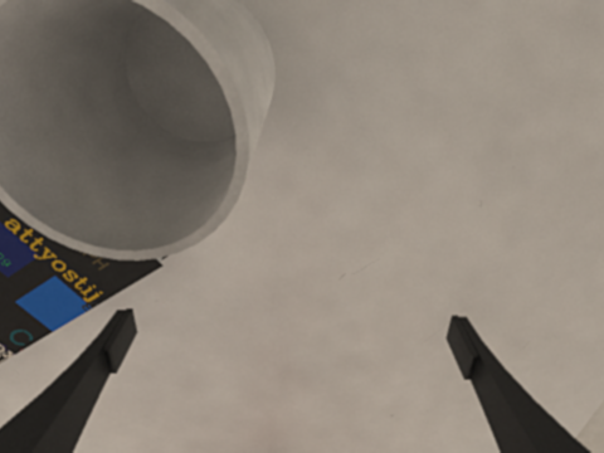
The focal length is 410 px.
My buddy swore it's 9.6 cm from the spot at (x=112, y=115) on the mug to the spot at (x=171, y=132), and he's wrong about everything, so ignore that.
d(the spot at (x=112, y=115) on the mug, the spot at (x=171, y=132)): 3.3 cm
